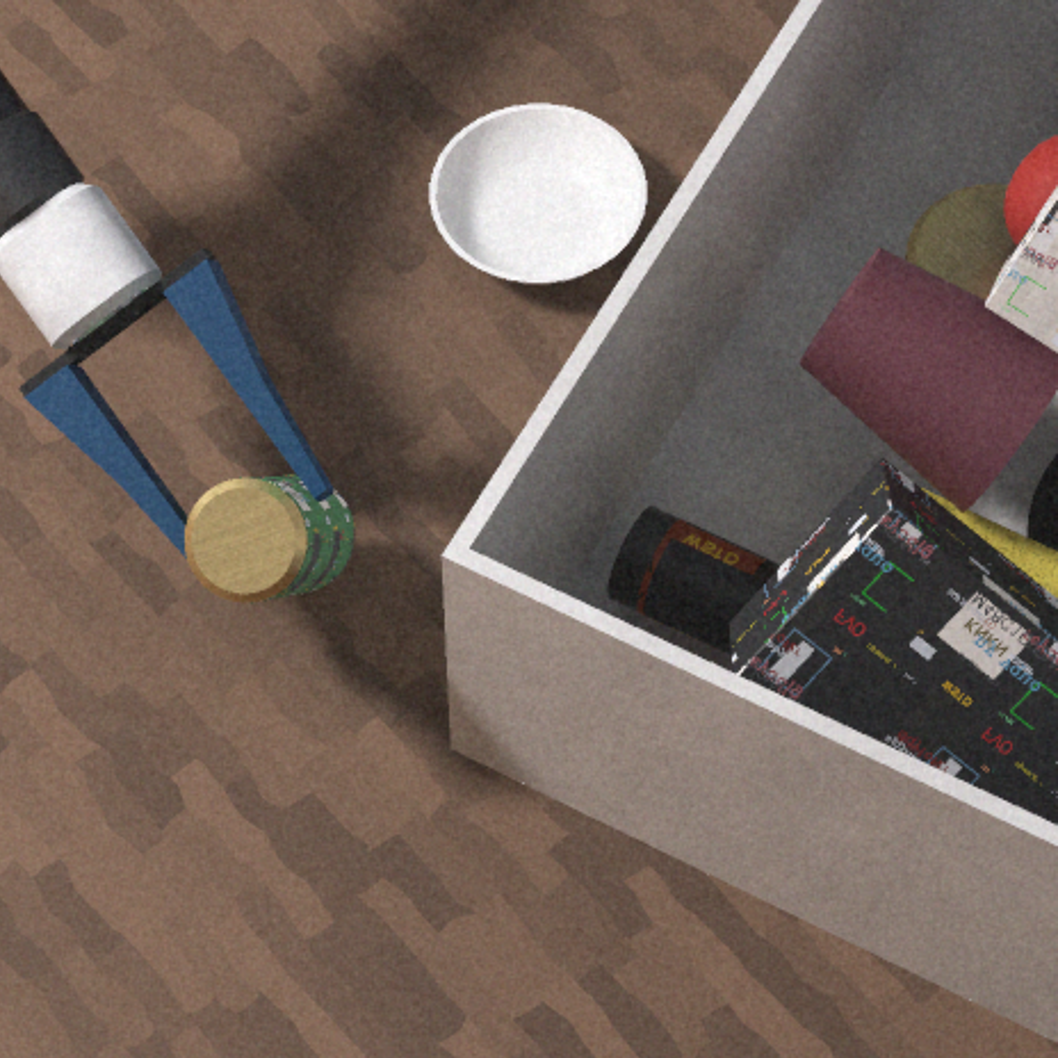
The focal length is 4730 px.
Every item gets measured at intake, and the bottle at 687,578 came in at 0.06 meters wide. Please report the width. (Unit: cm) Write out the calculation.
Actual size ≈ 6.0 cm (as stated)
Answer: 6.0 cm
